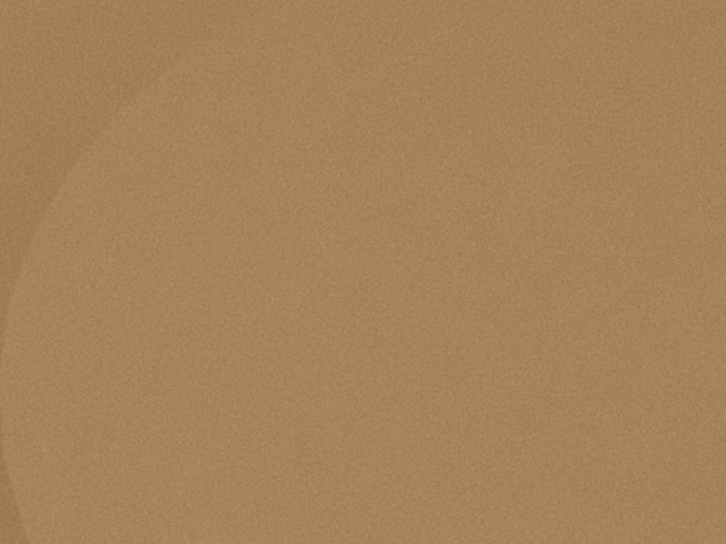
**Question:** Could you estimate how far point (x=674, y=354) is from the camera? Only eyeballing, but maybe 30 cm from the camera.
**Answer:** approximately 38.3 cm

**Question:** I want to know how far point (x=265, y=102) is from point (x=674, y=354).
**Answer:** approximately 7.3 cm

